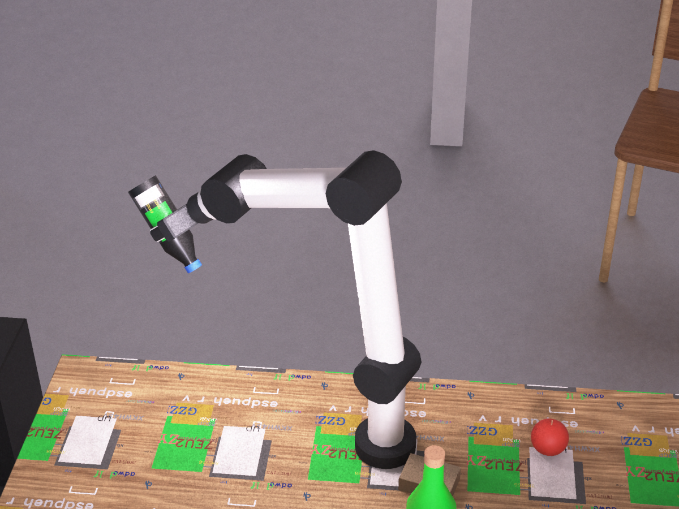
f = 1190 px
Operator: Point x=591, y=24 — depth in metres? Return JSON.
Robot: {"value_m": 4.98}
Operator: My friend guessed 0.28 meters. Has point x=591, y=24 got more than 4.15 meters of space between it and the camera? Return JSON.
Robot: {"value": true}
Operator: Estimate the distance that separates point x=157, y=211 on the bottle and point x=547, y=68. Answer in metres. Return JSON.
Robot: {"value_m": 2.86}
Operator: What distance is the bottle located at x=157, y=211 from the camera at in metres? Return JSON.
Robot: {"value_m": 2.13}
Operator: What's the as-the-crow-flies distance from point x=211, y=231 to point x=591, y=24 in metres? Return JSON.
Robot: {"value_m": 2.08}
